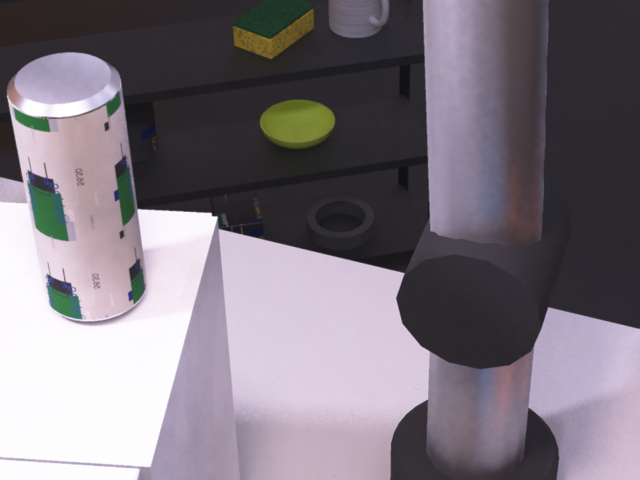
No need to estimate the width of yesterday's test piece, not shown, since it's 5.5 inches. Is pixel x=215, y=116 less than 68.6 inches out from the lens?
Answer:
Nope
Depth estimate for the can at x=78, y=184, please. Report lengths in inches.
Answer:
Around 27.2 inches
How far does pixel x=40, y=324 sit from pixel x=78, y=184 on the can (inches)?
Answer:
Around 3.8 inches
